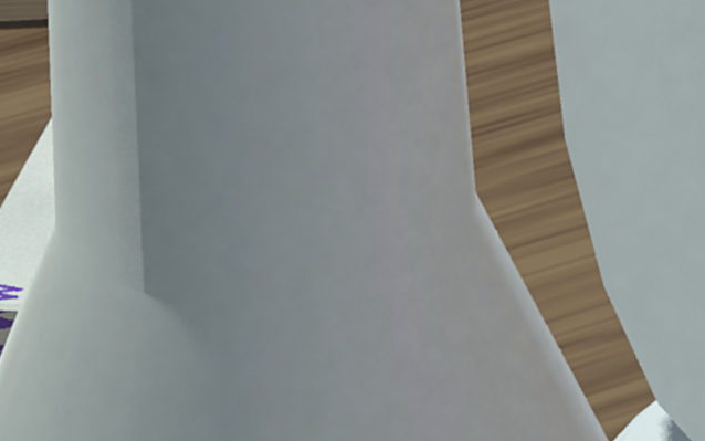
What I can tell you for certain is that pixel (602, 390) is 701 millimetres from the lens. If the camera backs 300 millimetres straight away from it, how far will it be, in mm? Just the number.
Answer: 1001
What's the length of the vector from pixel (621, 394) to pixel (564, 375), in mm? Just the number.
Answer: 382
